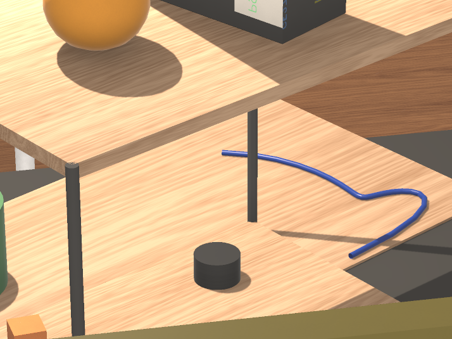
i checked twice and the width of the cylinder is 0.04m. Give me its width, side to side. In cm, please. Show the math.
Actual span = 4.0 cm (your figure)
No estimate is needed, so the answer is 4.0 cm.
